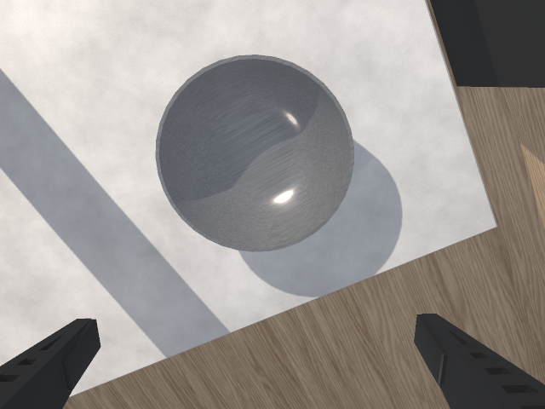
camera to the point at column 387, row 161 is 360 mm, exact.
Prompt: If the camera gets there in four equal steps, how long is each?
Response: 90 mm

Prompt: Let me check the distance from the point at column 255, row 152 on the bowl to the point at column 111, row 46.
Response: 155 mm

